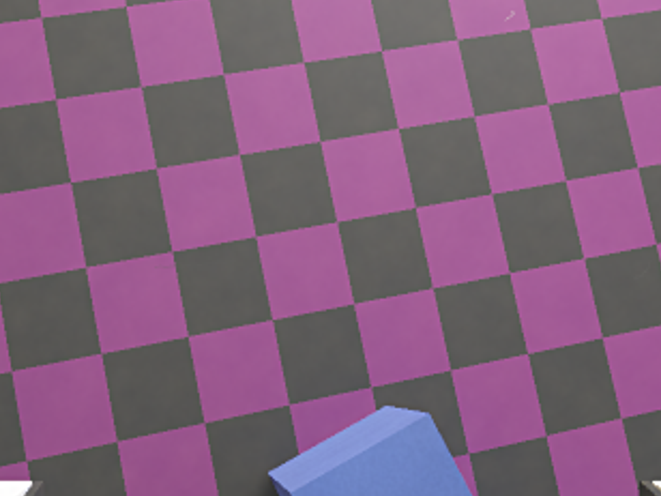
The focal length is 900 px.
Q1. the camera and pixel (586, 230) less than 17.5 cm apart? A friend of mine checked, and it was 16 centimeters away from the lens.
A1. Yes

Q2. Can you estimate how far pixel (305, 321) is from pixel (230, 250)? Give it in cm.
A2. I get 1.7 cm.

